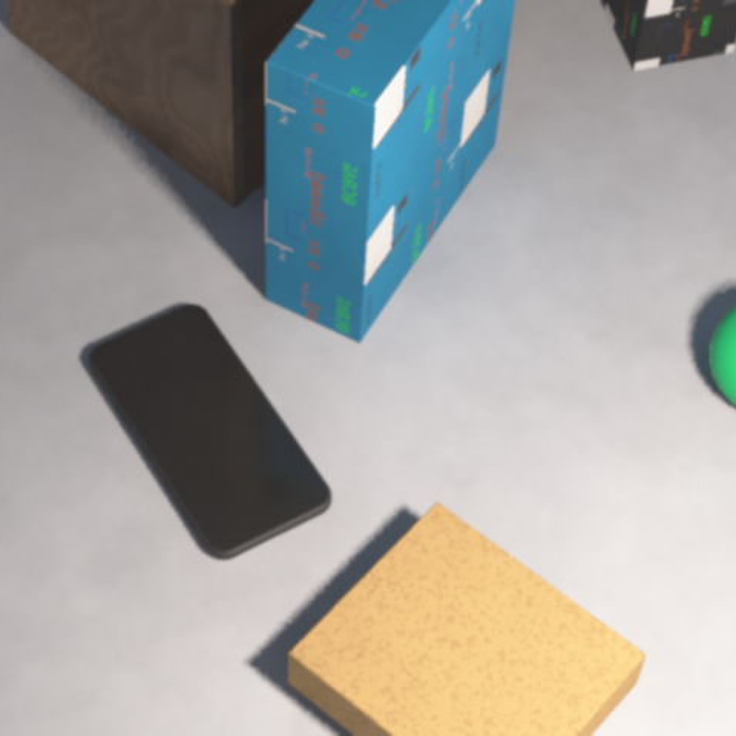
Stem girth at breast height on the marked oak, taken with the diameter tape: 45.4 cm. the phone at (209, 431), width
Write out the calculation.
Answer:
Depth ≈ 112.0 cm
Edges: (153, 465), (264, 394)
Apparent span = sqrt((264 - 153)^2 + (465 - 394)^2) = 132 px
Focal length ≈ 2060 px
Actual span = depth * apparent span / focal length = 112.0 * 132 / 2060 = 7.2 cm
